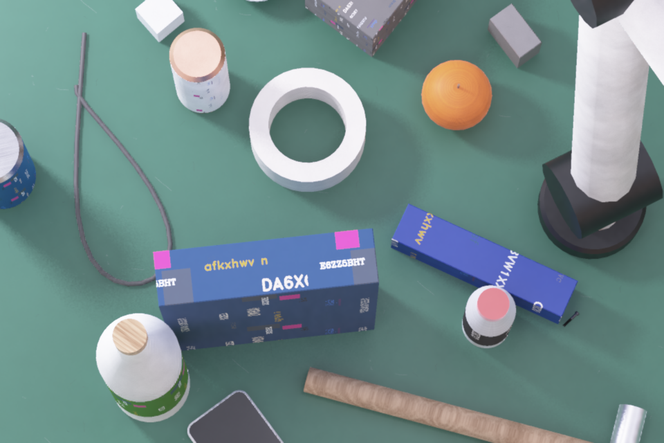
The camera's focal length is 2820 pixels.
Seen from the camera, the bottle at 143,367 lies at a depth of 2.5 metres.
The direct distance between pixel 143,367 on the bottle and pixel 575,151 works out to 0.43 metres.
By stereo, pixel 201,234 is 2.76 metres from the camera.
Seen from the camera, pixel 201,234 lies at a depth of 2.76 metres.
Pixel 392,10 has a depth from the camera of 2.73 metres.
